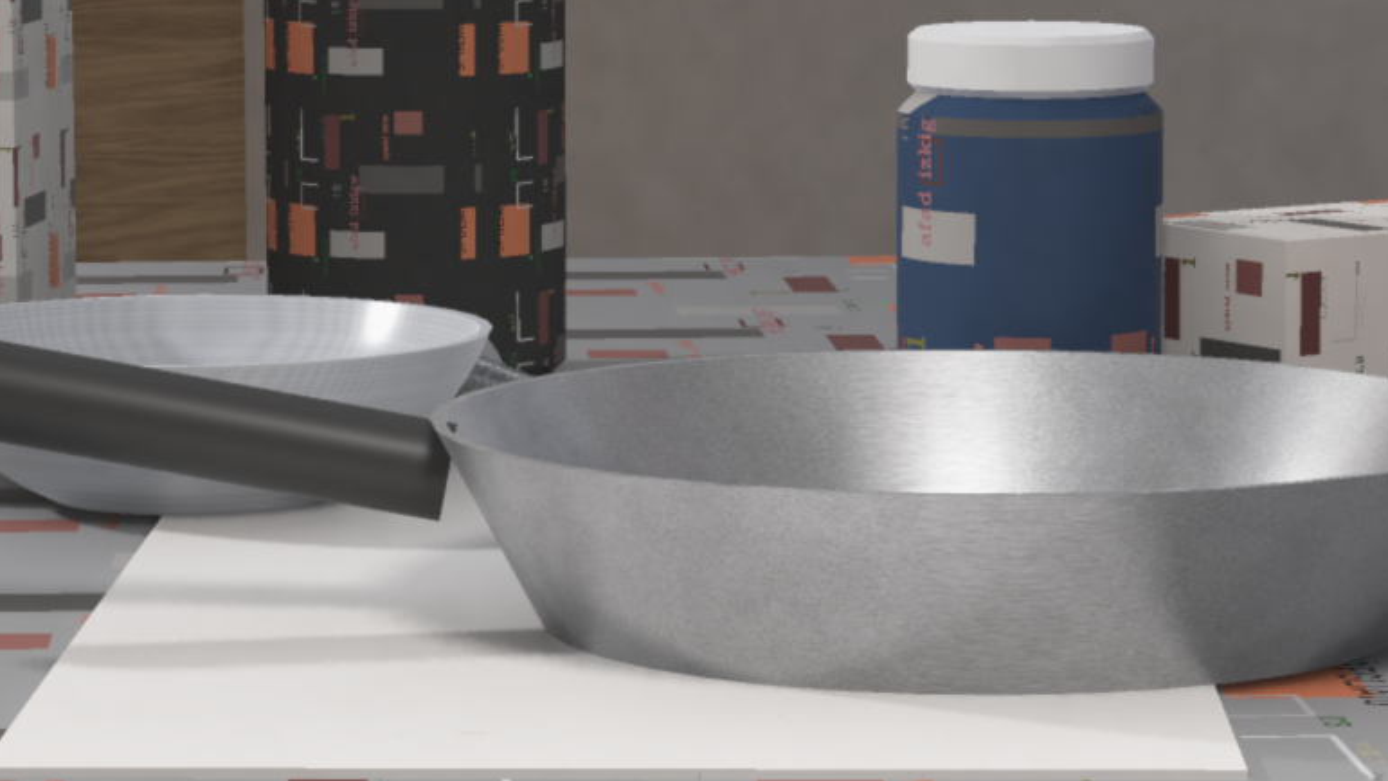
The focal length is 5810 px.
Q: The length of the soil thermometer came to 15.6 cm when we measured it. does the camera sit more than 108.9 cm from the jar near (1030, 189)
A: yes
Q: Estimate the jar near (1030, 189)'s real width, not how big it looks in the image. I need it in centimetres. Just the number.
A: 6.5
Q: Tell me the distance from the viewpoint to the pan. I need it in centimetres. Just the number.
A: 118
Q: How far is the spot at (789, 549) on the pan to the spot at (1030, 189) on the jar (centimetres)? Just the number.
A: 24.7
